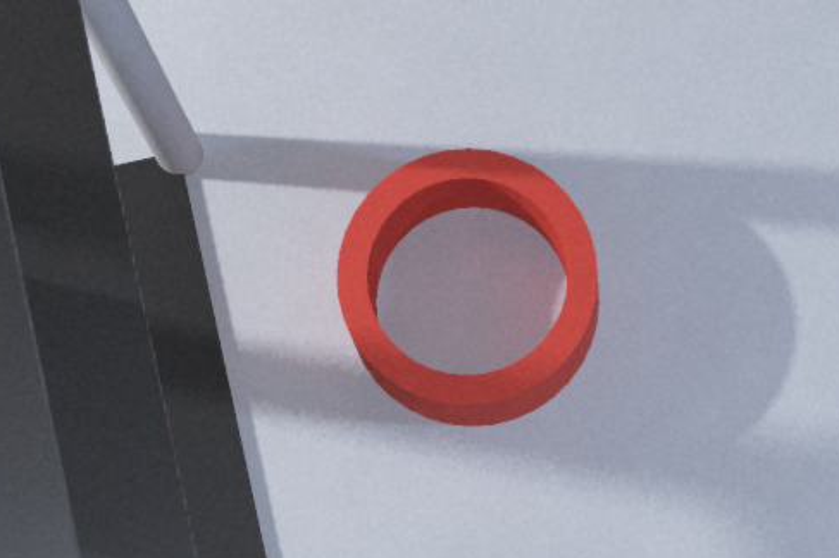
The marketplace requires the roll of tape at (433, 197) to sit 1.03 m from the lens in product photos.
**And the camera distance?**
1.29 m

